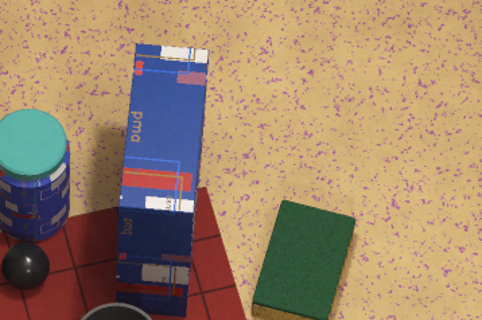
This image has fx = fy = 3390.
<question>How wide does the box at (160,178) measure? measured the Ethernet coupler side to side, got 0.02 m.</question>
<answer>0.06 m.</answer>
